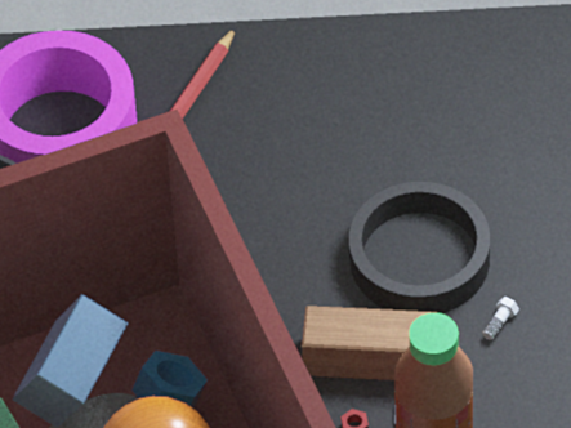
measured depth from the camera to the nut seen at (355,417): 2.86 m
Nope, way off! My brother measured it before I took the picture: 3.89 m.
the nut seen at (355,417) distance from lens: 3.89 m
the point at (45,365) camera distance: 3.73 m
